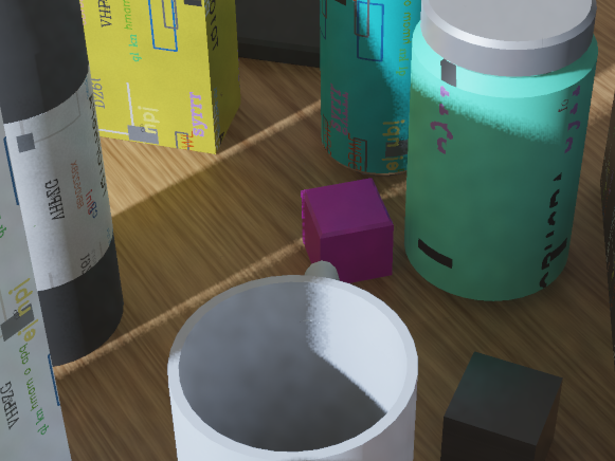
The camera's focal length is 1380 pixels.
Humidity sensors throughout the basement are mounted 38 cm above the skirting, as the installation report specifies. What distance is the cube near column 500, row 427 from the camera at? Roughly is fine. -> About 45 cm
